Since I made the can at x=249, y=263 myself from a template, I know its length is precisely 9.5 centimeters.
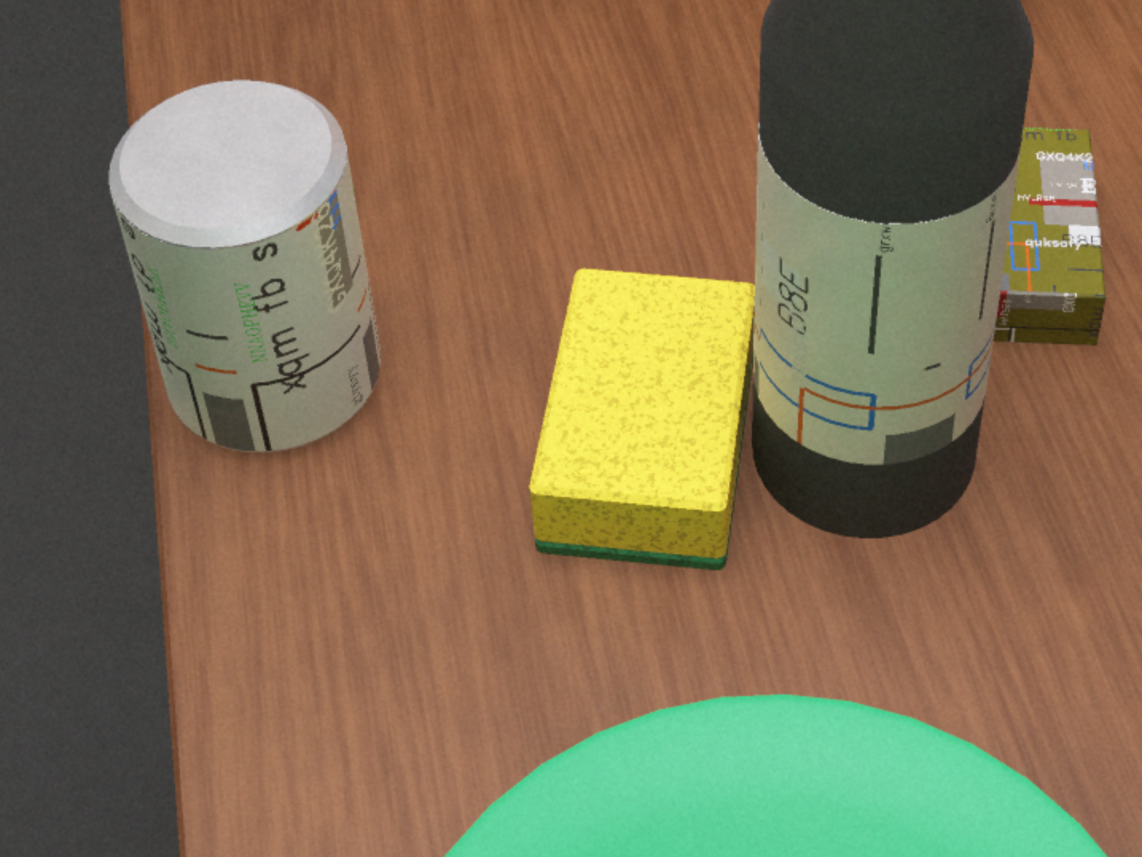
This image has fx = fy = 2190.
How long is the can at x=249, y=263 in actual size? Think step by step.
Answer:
Physical size = 9.5 cm (from the question)
Answer: 9.5 cm
